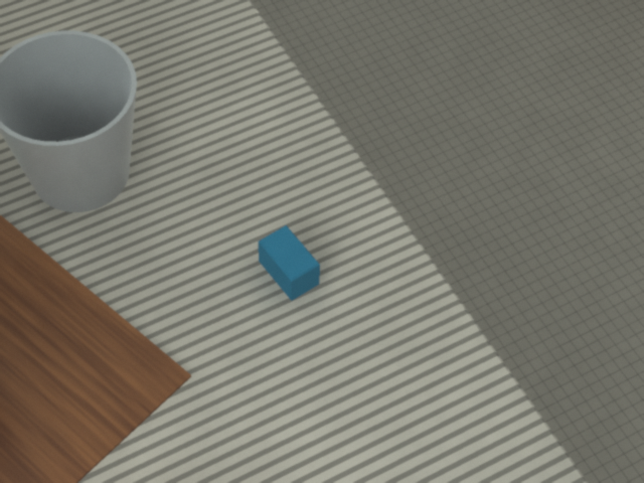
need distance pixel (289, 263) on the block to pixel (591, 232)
~1.193 metres

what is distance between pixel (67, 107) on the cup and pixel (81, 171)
~0.077 metres

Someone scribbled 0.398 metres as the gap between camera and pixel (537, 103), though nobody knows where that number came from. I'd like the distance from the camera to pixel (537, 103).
~2.021 metres

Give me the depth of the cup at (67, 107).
~0.826 metres

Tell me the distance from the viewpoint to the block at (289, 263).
~0.767 metres

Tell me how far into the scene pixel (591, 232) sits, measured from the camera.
~1.882 metres

